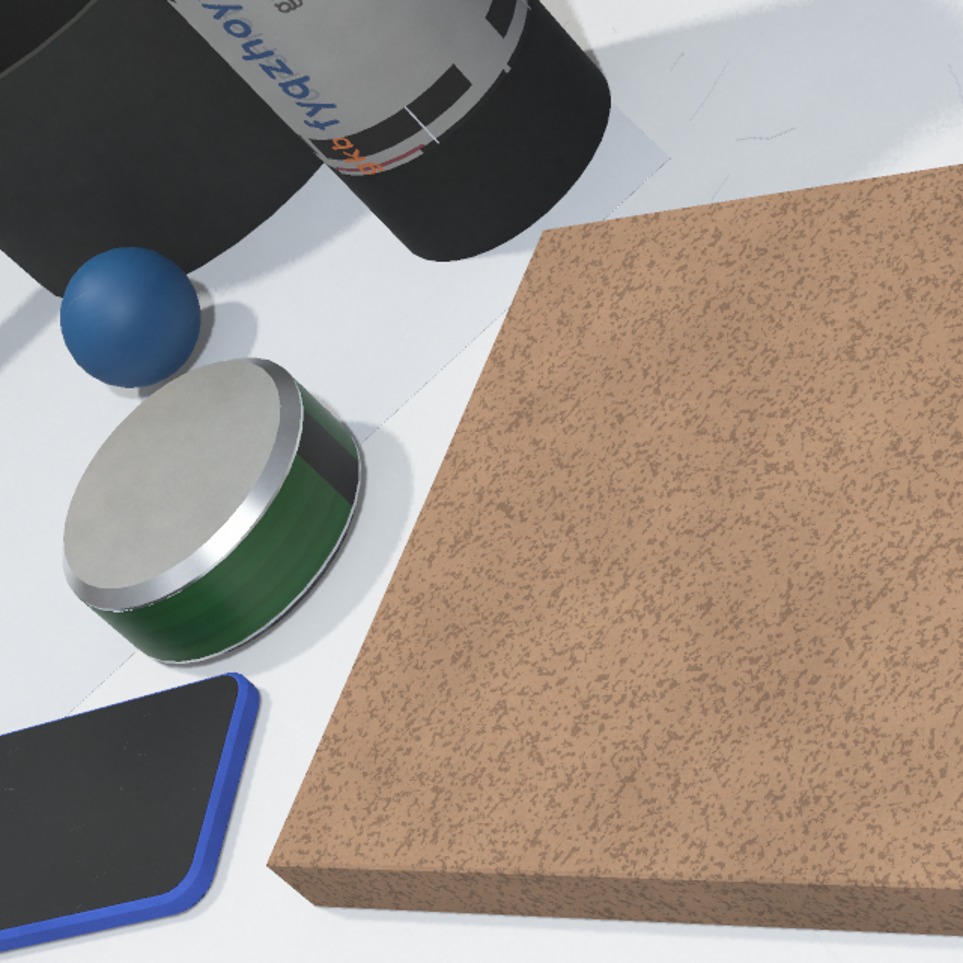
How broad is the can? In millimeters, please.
83
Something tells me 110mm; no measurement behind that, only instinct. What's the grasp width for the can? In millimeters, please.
83
